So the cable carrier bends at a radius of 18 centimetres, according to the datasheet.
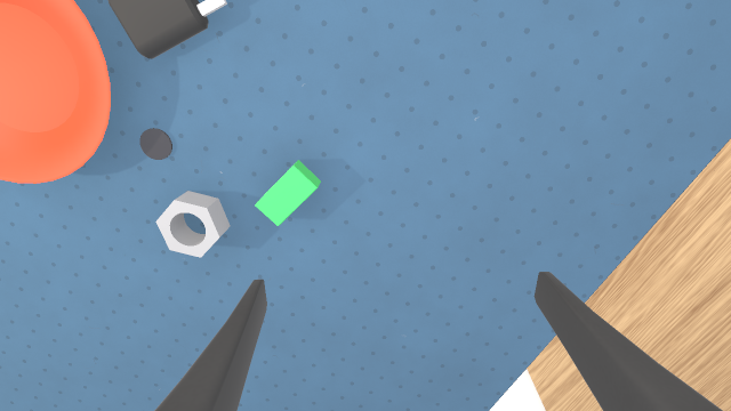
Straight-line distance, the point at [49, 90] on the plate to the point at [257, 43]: 14 centimetres.
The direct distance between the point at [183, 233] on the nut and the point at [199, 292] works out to 6 centimetres.
